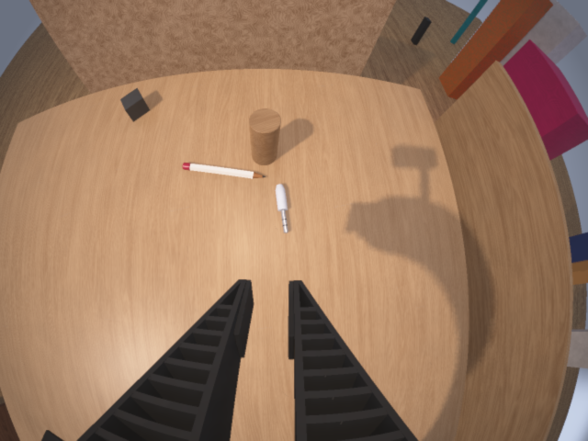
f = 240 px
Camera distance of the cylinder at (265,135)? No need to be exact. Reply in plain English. The cylinder at (265,135) is at a depth of 25 cm.
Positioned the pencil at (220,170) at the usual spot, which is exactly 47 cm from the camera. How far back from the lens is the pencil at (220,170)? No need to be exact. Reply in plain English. The camera is separated from the pencil at (220,170) by 47 cm.
